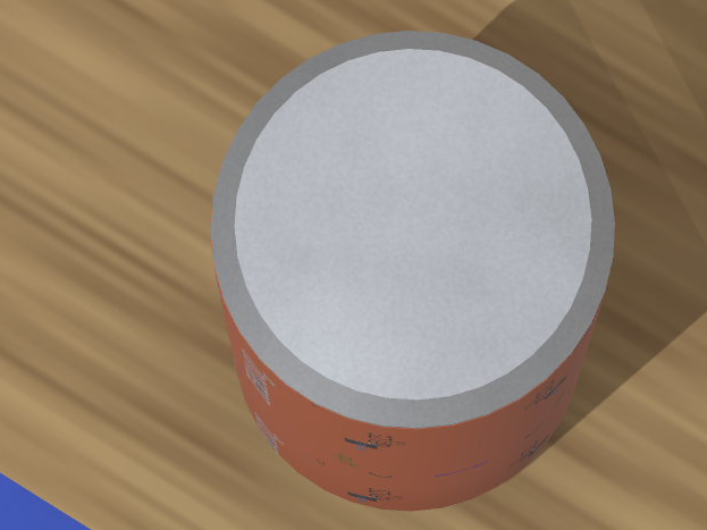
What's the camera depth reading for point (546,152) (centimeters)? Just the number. 67.8
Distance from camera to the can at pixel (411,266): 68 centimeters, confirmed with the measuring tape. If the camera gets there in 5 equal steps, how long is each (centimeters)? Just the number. 13.6
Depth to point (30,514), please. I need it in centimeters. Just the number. 79.7
